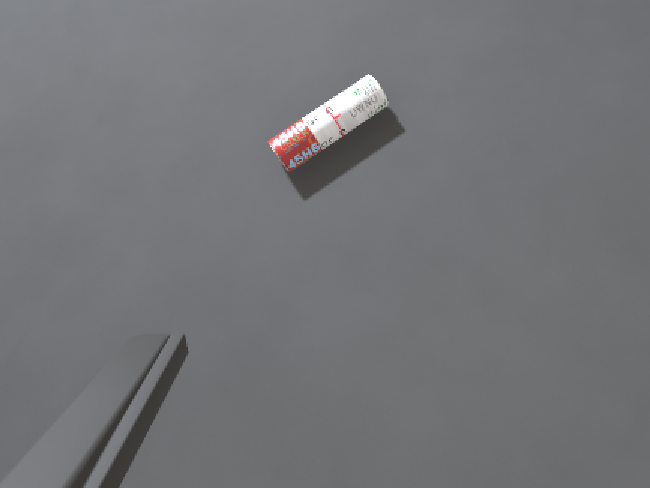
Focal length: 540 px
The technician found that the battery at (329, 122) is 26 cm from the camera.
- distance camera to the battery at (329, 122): 26 cm
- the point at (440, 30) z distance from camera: 28 cm
